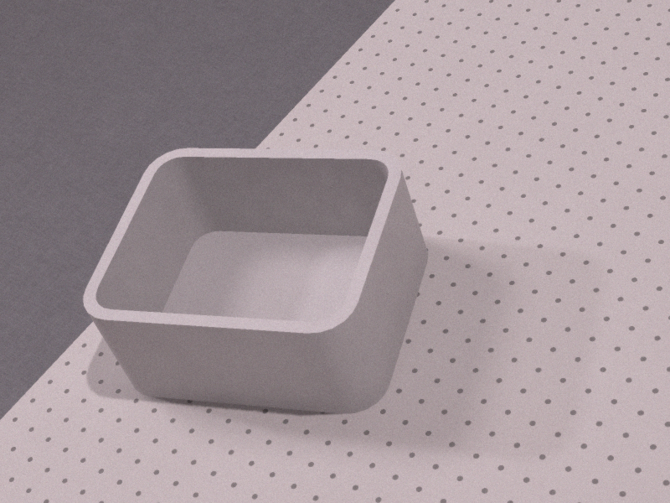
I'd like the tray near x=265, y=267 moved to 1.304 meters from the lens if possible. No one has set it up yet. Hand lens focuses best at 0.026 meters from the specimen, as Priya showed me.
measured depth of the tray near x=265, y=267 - 0.49 meters
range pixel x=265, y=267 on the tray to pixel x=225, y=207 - 0.028 meters
